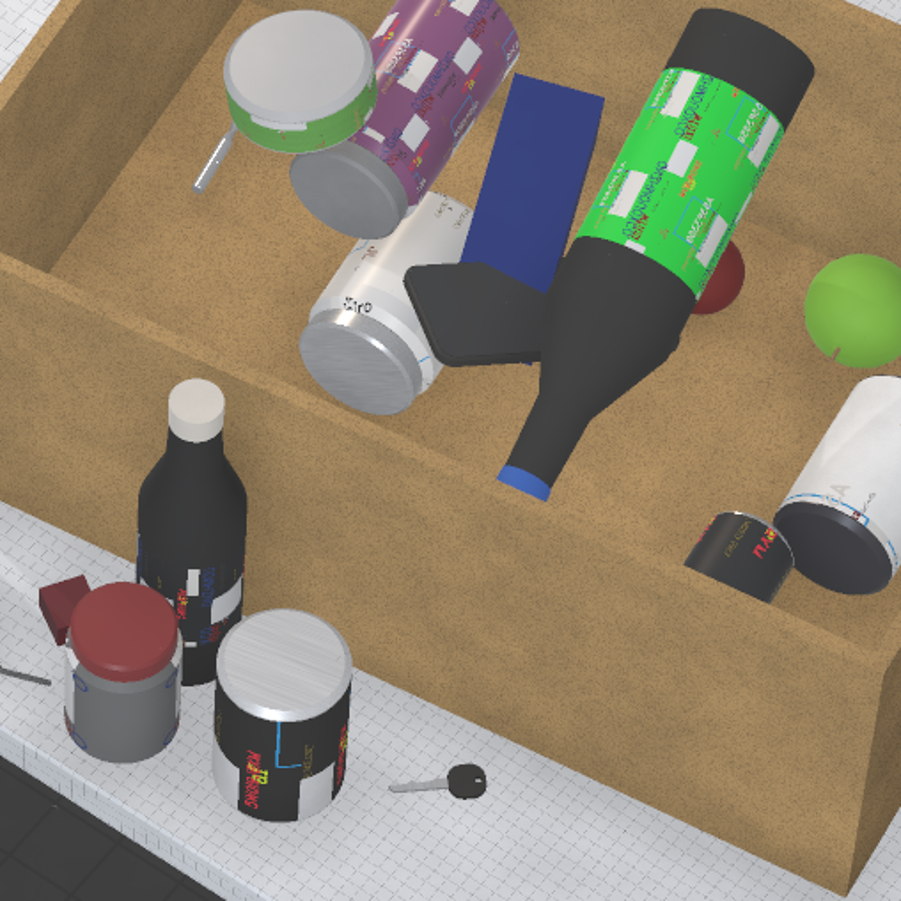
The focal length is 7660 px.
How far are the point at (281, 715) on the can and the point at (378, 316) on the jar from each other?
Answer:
~0.3 metres
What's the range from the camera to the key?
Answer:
~4.25 metres
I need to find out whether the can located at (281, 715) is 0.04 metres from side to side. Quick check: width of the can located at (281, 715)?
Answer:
~0.07 metres
